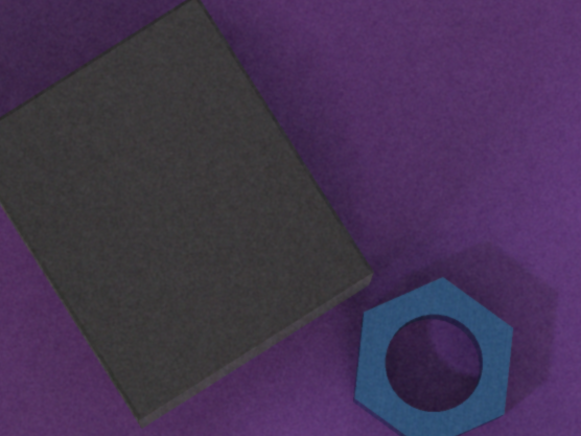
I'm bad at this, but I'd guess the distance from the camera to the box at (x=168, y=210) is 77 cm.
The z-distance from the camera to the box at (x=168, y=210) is 113 cm.
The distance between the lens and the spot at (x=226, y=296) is 112 cm.
